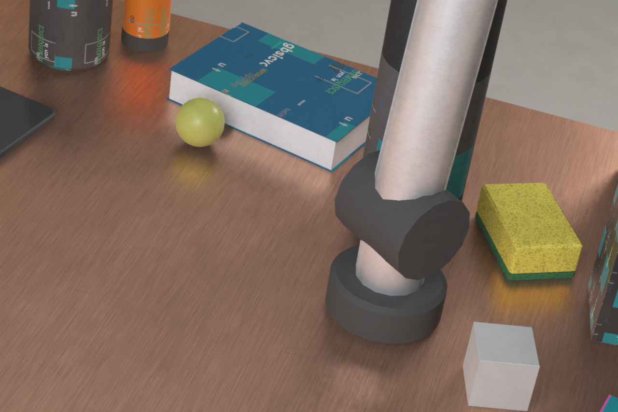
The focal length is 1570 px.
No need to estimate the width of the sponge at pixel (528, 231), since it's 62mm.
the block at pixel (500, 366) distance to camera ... 1055mm
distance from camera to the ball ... 1268mm
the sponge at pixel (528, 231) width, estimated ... 62mm
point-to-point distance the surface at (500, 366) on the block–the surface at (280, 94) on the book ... 367mm
